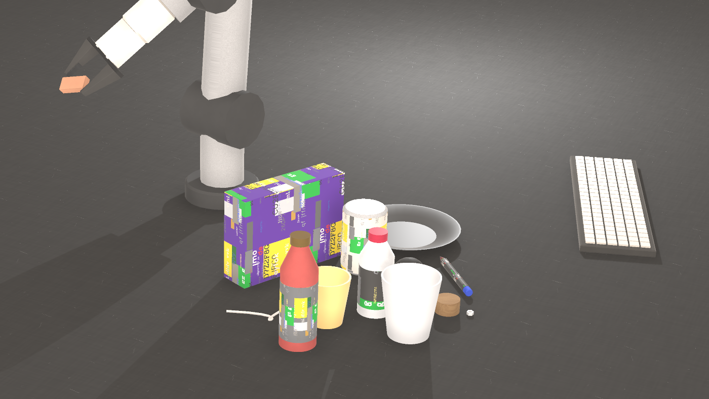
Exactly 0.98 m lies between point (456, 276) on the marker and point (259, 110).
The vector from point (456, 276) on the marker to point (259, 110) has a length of 0.98 m.
